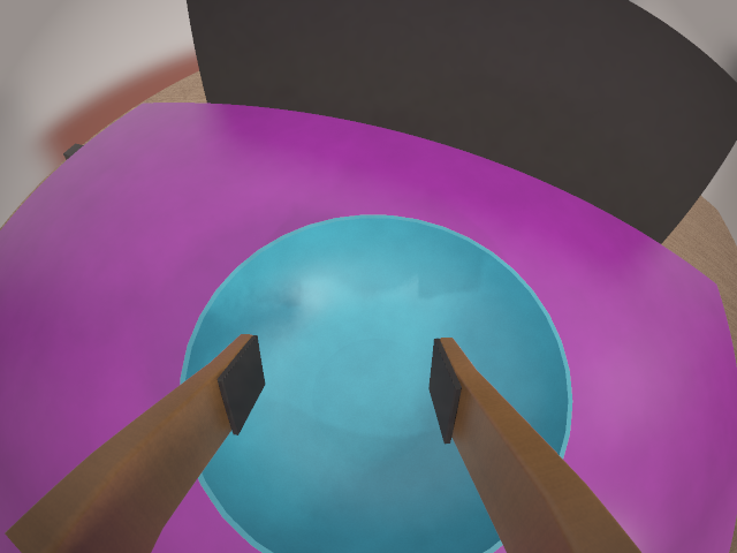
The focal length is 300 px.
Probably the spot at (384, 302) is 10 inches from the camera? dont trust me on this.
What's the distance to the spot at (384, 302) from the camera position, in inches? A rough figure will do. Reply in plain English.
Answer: The camera is 8 inches from the spot at (384, 302).
